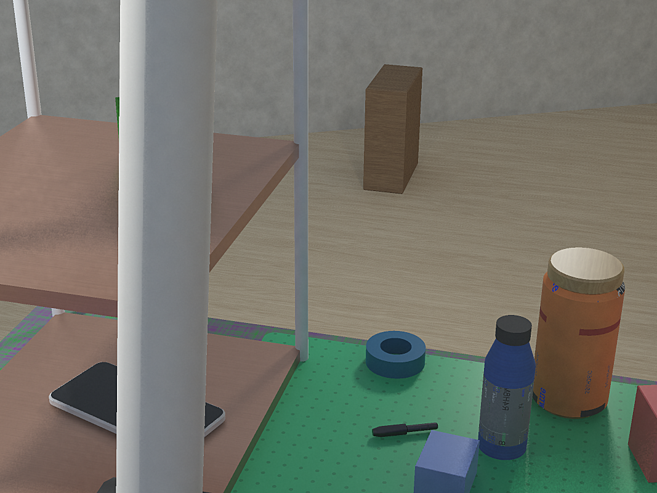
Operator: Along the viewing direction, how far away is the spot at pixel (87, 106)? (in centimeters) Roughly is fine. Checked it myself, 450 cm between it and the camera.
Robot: 450 cm
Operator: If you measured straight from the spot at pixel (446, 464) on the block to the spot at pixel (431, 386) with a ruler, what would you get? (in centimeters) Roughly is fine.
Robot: About 19 cm
